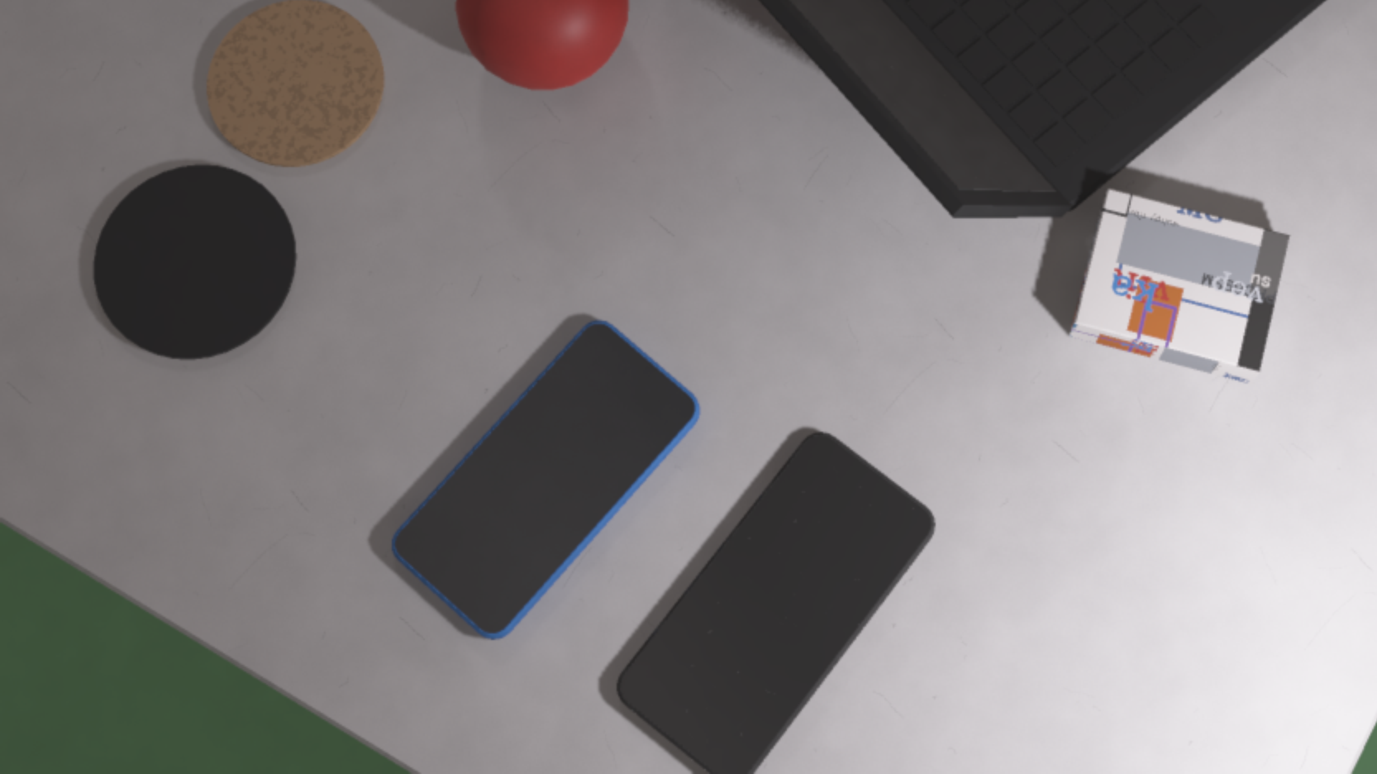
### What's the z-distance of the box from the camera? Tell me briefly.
Roughly 111.2 centimetres.

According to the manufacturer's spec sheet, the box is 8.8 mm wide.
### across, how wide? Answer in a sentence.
That 8.8 mm doesn't fit this picture. I'd estimate 8.8 centimetres.

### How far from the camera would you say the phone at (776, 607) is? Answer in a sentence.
It's roughly 108.3 centimetres from the lens.

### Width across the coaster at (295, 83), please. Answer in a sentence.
I'd put it at 8.6 centimetres.

